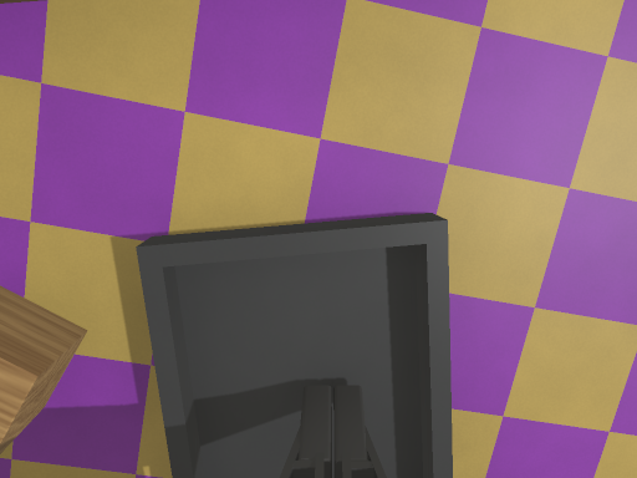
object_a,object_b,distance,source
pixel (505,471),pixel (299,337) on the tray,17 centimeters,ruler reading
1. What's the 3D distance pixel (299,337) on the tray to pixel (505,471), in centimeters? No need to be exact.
17 centimeters
